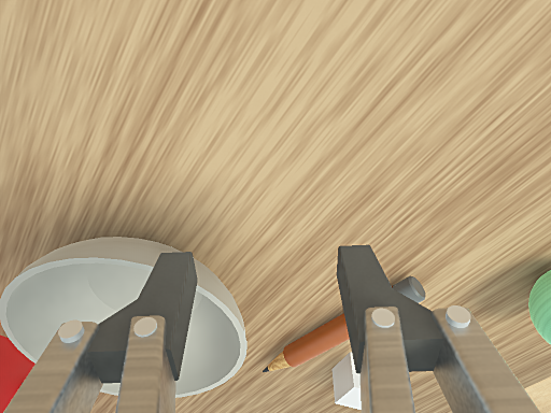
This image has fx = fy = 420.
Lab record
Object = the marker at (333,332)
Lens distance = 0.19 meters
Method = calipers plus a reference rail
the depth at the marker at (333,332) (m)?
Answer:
0.19 meters.
